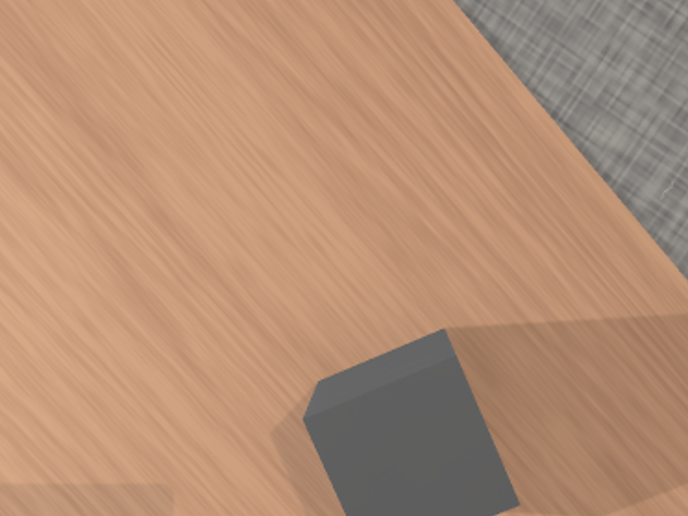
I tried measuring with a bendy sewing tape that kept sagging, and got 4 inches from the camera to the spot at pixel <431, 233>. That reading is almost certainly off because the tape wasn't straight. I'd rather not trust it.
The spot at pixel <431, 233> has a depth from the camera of 10 inches.
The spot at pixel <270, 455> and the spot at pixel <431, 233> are 4 inches apart.
